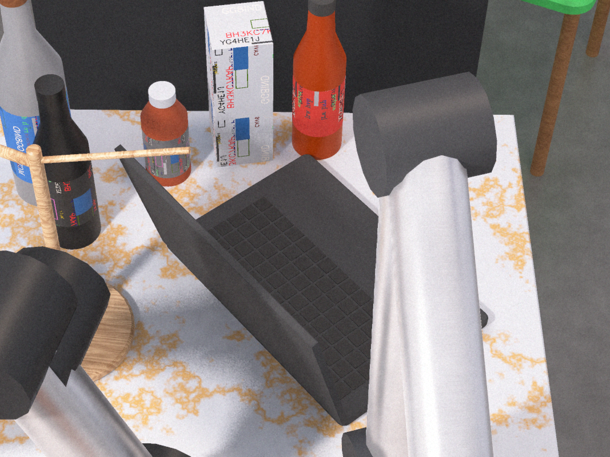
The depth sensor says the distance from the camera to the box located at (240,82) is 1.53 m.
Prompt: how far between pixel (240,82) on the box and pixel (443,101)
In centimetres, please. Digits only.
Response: 62.8

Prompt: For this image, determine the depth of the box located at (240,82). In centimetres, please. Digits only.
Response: 153

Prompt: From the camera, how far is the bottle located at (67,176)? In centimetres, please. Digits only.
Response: 145.6

